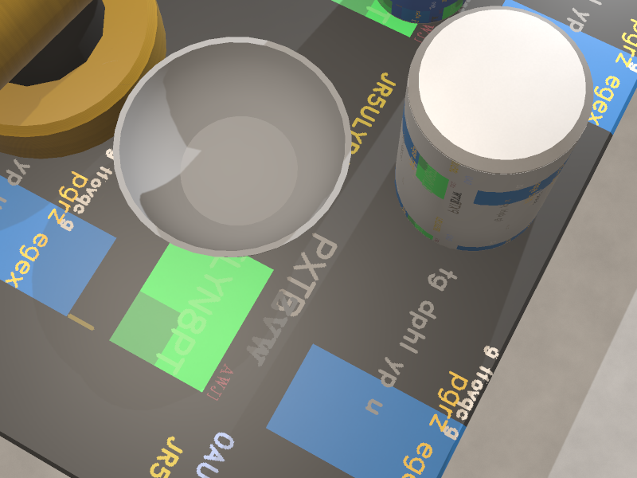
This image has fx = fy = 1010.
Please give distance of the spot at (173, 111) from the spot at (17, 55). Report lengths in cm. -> 9.7
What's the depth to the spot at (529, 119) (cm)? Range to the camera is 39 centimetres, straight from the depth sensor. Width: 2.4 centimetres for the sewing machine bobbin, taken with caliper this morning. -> 39
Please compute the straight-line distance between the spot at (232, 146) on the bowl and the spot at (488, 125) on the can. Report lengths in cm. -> 15.7
